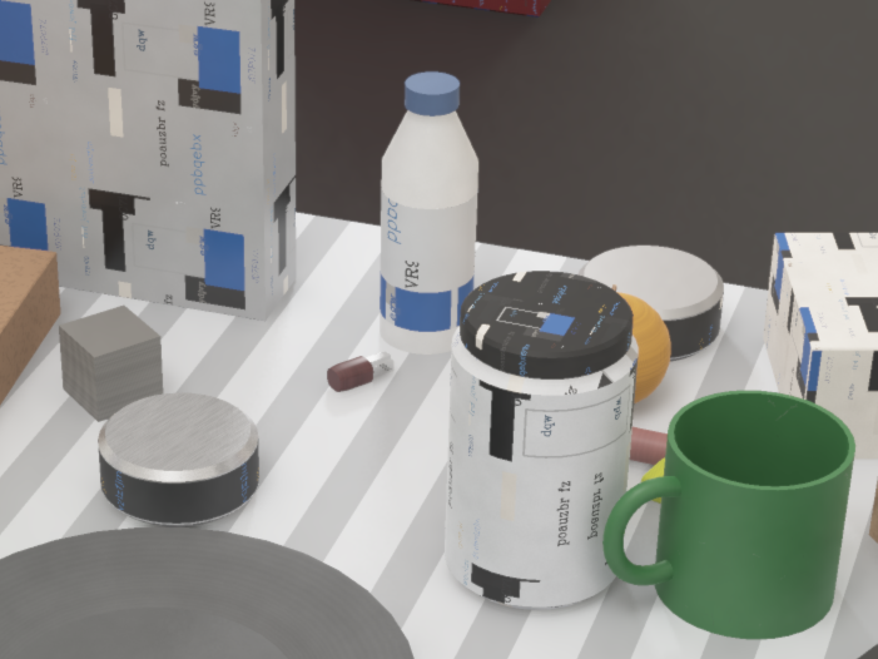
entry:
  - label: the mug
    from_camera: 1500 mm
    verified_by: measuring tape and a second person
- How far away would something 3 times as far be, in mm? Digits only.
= 4500
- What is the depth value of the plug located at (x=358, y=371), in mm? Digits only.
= 1797
